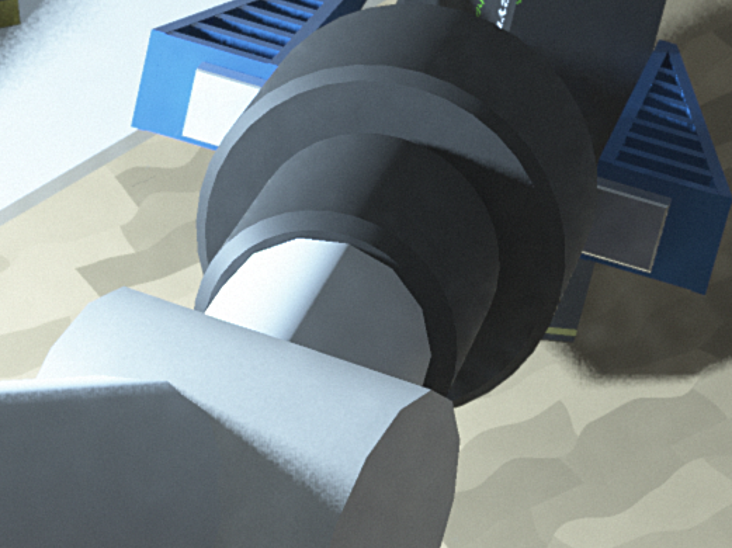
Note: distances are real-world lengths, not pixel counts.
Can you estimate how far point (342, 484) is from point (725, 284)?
38.1 centimeters

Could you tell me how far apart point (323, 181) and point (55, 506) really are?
14.3 centimeters

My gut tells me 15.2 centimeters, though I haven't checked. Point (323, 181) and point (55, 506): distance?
14.3 centimeters

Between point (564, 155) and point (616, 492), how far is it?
17.7 centimeters

